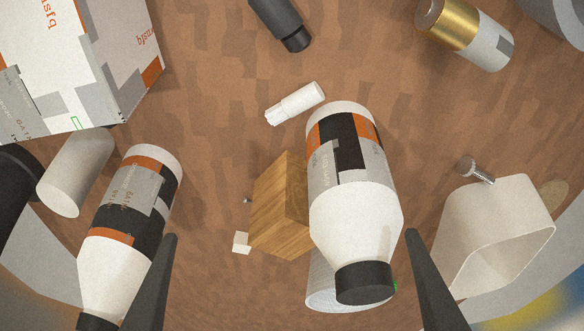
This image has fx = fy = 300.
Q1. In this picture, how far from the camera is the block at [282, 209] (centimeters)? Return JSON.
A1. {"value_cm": 20.3}

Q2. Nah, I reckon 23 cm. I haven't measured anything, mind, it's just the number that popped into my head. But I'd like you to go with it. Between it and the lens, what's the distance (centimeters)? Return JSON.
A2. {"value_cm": 20.3}

